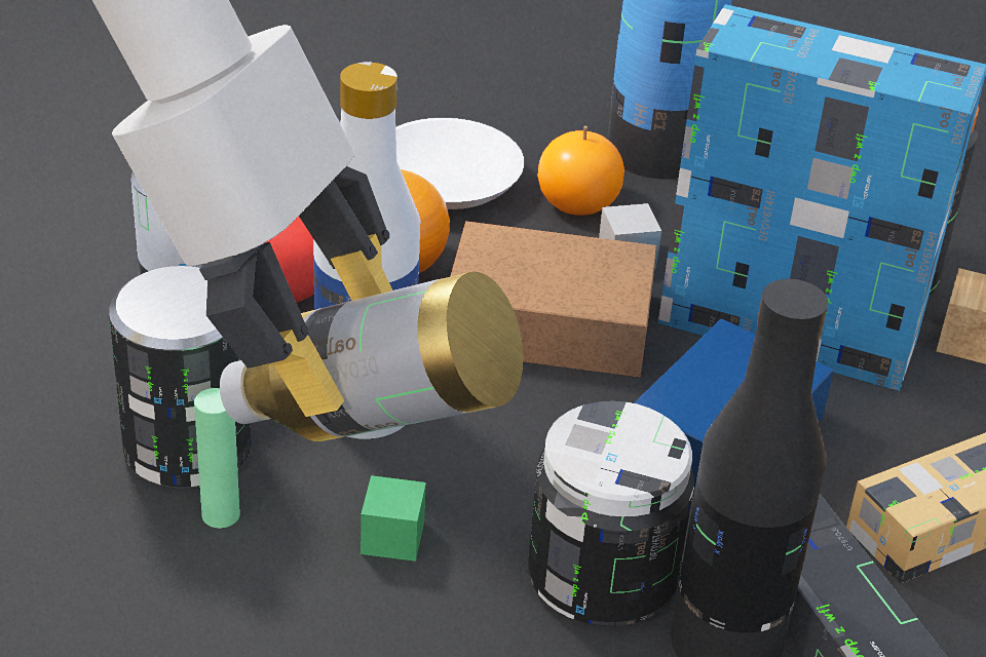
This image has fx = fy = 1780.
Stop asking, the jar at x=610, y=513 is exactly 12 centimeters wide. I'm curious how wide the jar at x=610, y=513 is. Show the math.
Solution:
True size ≈ 12.0 cm (given)
There's nothing to calculate: the width is 12.0 cm.
